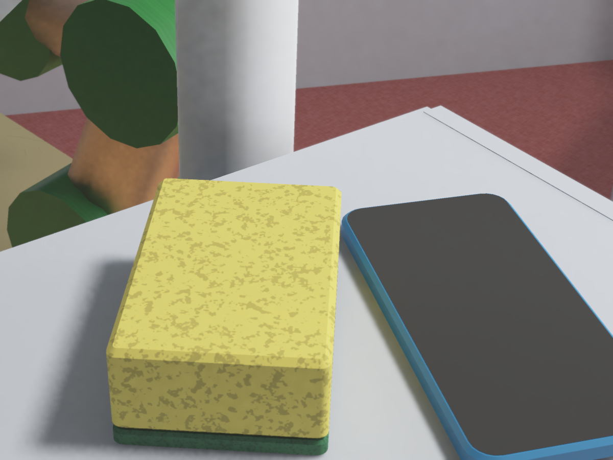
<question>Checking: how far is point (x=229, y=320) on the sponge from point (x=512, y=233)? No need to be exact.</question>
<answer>Approximately 6 inches.</answer>
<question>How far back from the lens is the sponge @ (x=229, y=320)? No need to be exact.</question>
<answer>Approximately 14 inches.</answer>
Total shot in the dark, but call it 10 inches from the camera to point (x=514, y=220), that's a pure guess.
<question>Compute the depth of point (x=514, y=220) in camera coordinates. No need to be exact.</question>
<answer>Approximately 18 inches.</answer>
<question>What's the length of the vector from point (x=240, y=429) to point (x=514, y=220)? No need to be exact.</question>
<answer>Approximately 6 inches.</answer>
